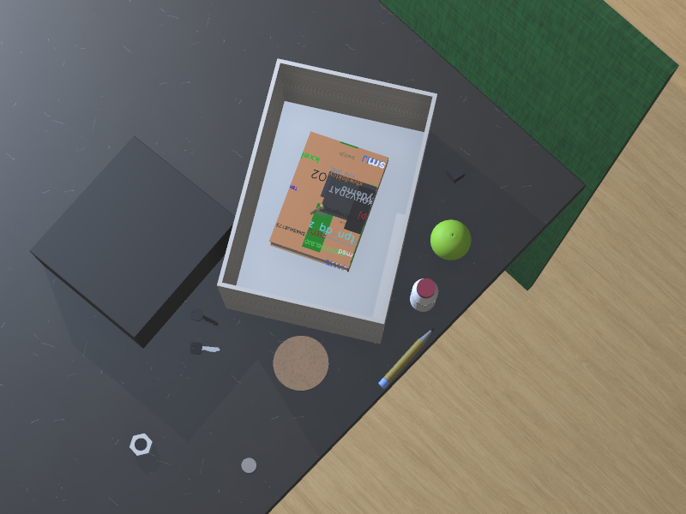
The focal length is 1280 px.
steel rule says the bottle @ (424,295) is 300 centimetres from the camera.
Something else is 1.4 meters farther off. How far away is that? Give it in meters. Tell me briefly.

That comes to 4.4 meters.

